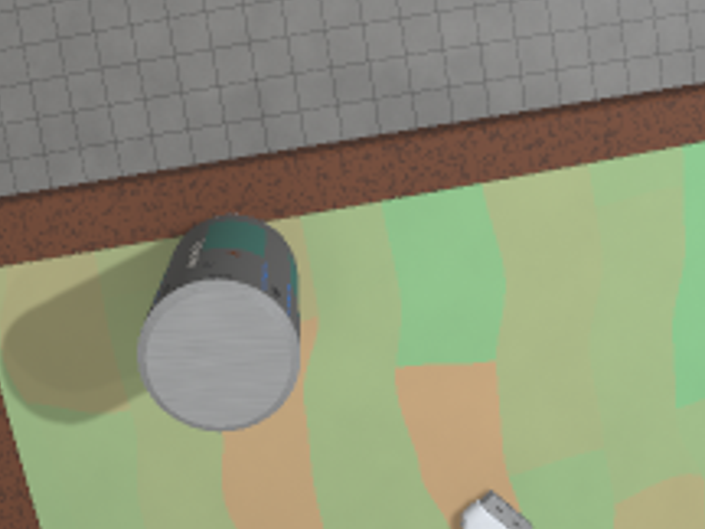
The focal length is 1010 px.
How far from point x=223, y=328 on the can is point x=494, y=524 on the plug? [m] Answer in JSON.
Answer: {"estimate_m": 0.239}
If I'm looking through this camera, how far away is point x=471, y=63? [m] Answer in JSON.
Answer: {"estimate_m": 1.167}
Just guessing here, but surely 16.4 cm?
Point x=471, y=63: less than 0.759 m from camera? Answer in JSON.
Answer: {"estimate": false}
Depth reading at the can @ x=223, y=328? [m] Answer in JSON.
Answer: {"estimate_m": 0.394}
